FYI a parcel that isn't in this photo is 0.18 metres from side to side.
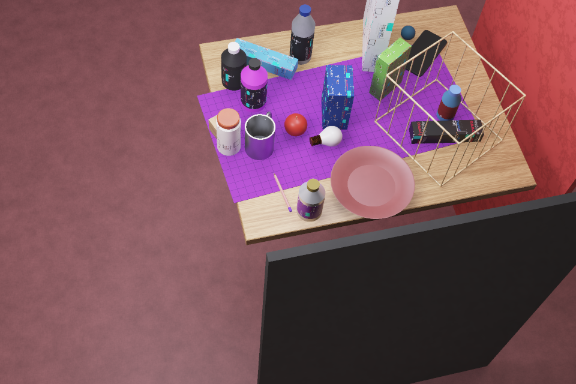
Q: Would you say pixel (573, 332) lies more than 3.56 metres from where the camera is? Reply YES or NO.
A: NO.
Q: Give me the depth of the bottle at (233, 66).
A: 2.1 metres.
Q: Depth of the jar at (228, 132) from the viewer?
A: 1.98 metres.
